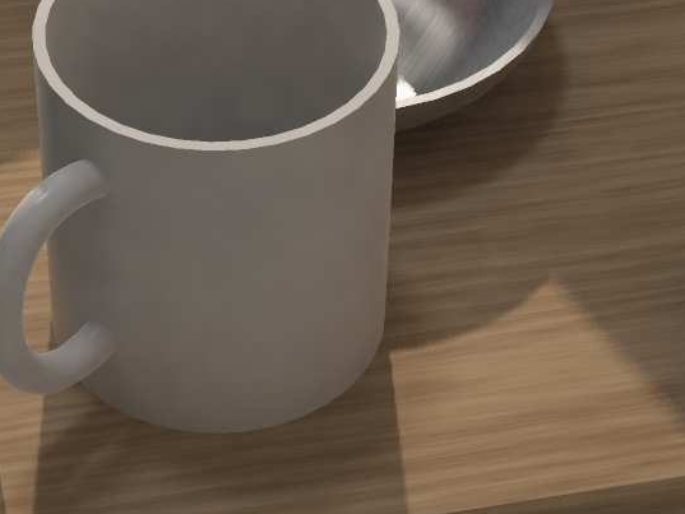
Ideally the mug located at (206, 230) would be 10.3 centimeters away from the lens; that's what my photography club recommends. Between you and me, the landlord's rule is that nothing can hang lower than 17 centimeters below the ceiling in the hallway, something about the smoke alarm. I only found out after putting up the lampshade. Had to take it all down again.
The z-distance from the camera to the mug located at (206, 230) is 60.9 centimeters.
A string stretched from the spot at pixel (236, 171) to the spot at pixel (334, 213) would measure 3.4 centimeters.
